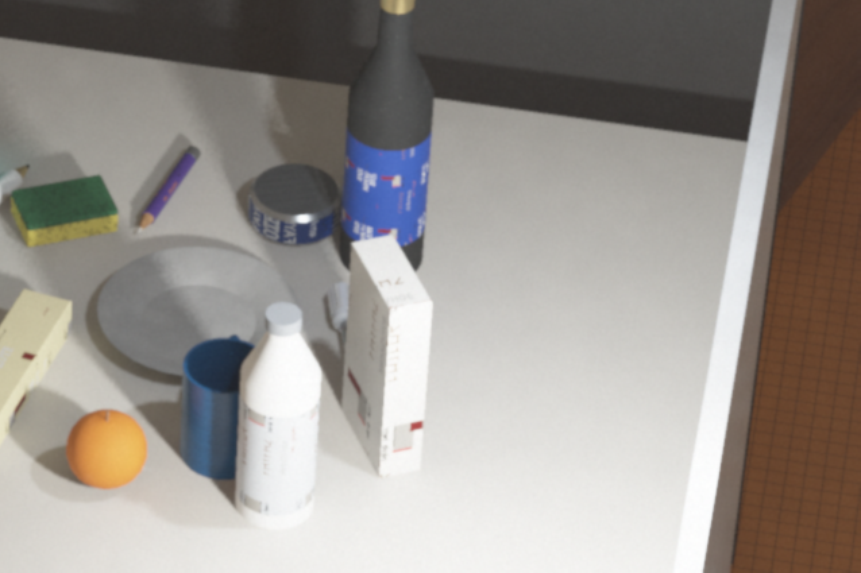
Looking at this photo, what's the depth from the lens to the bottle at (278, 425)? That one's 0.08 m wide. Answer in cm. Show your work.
Real span = 8.0 cm (given)
Opposite edges: (240, 413), (318, 417)
Apparent span = √((318 - 240)² + (417 - 413)²) = 78 px
Focal length ≈ 4870 px
Depth = focal length × real span / apparent span = 4870 × 8.0 / 78 = 499.5 cm
